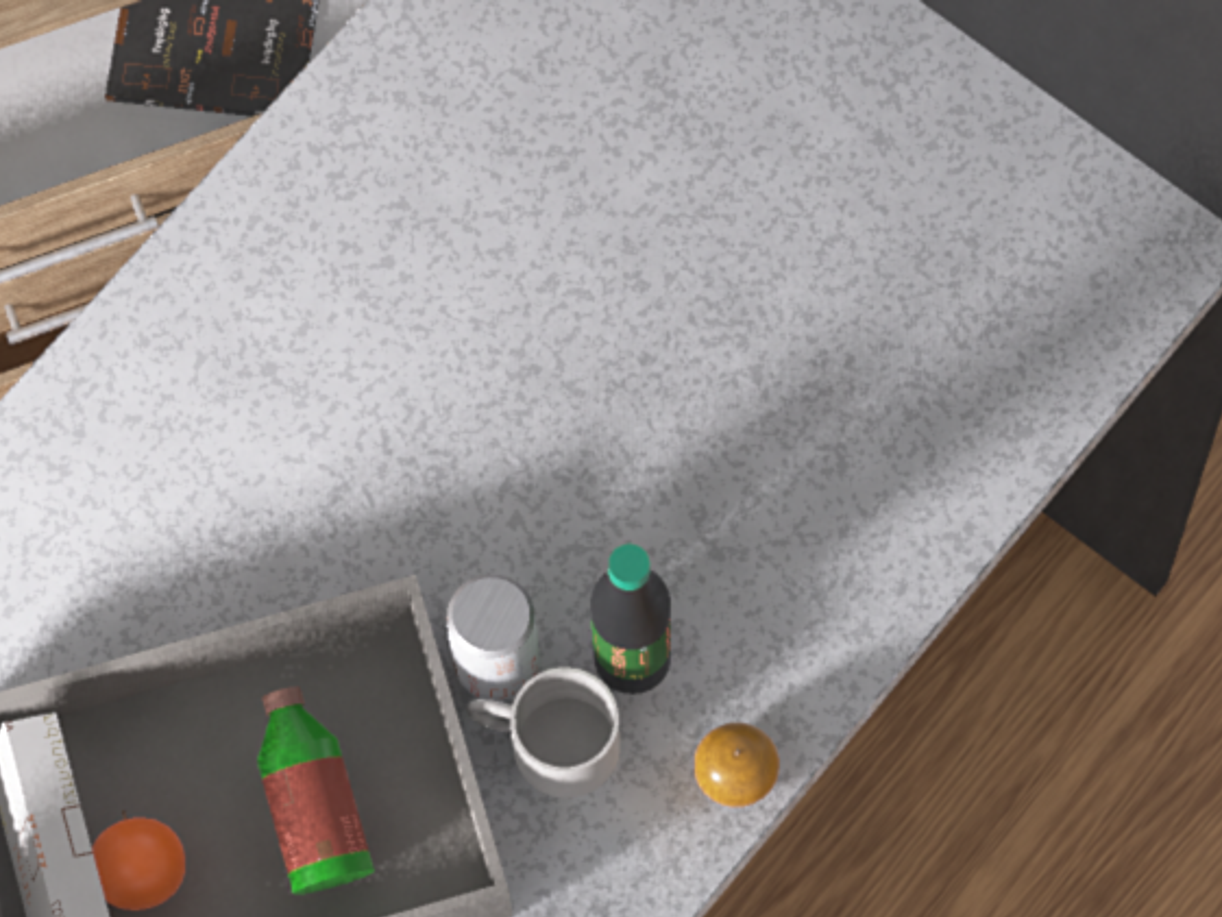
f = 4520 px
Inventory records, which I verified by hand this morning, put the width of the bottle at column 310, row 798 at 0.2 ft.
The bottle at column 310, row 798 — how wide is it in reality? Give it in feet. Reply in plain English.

0.2 ft wide.

